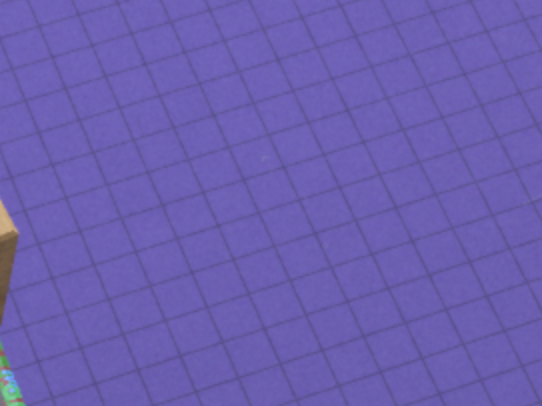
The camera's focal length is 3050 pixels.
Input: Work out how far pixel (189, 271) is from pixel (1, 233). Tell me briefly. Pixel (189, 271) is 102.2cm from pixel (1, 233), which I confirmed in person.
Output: The direct distance between pixel (189, 271) and pixel (1, 233) works out to 102.2cm.
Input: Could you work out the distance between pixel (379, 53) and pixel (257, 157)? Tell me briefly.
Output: The Euclidean distance from pixel (379, 53) to pixel (257, 157) measures 10.7cm.
